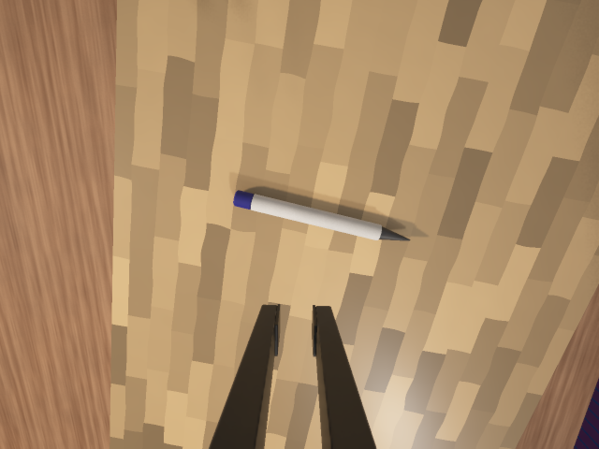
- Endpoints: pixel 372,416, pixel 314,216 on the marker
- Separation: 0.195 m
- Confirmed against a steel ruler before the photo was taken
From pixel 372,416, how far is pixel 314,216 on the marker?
0.195 m

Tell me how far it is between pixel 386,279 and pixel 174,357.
About 0.193 m

